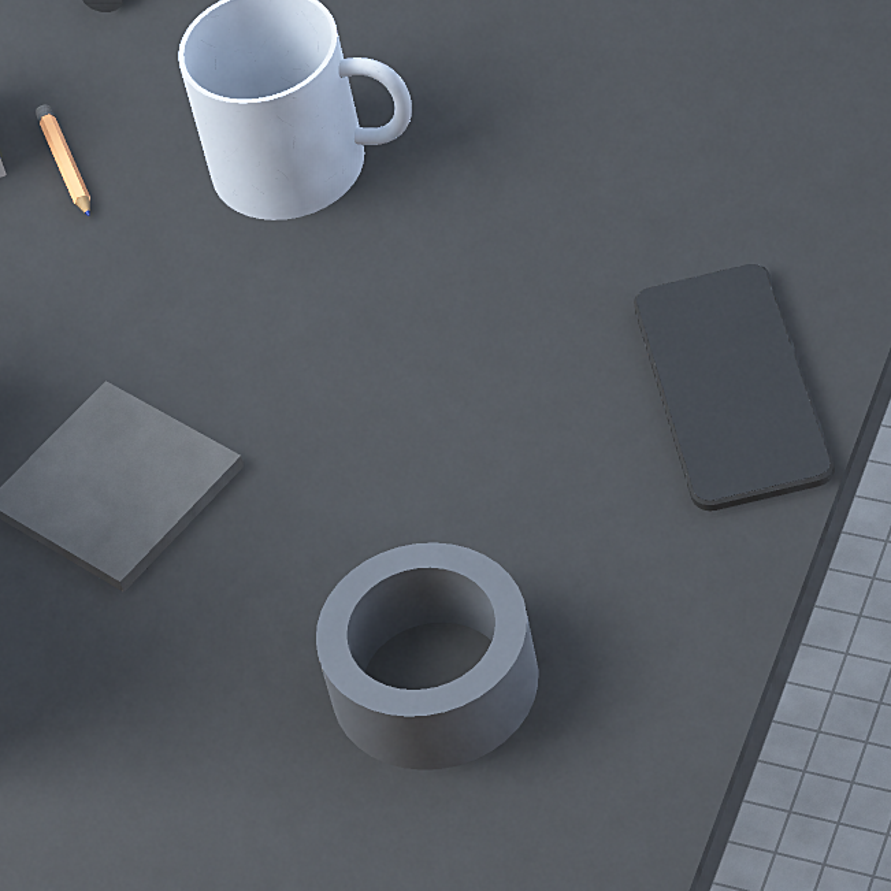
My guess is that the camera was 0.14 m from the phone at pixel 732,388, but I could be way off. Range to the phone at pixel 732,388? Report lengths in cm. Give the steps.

Real size ≈ 7.7 cm
Edges: (664, 407), (800, 366)
Size in pixels = sqrt((800 - 664)^2 + (407 - 366)^2) = 142 px
Focal length ≈ 3530 px
Depth = focal length * real size / size in pixels = 3530 * 7.7 / 142 = 191.4 cm
